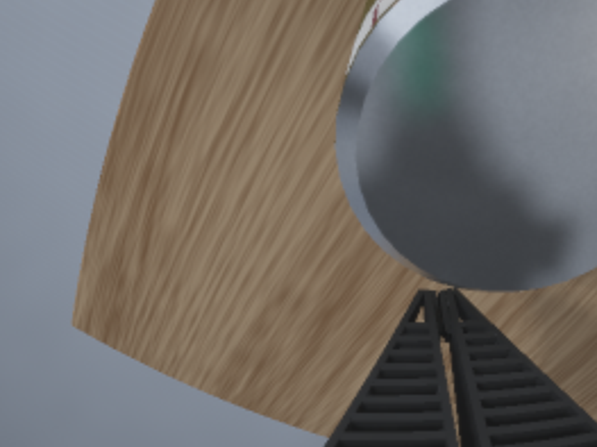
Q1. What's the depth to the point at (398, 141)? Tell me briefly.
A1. About 0.084 meters.

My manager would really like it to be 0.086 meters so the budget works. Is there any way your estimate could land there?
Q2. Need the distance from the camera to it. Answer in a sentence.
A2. That's 0.084 meters.

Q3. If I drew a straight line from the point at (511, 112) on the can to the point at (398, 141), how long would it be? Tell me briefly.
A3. Somewhere around 0.02 meters.

